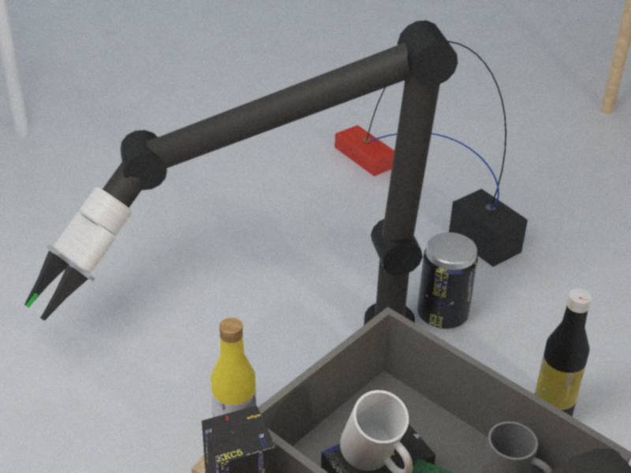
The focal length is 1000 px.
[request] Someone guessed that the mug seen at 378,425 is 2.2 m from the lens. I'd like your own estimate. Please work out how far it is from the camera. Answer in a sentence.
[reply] The mug seen at 378,425 sits about 1.33 m away.
